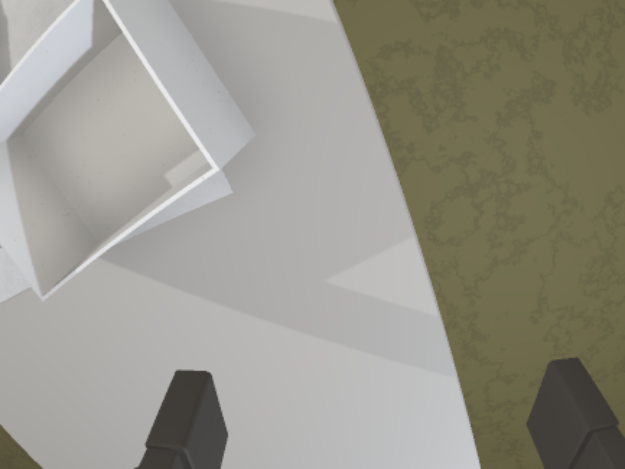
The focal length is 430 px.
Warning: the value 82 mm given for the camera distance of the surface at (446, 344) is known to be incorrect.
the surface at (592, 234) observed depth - 1001 mm.
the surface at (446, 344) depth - 320 mm.
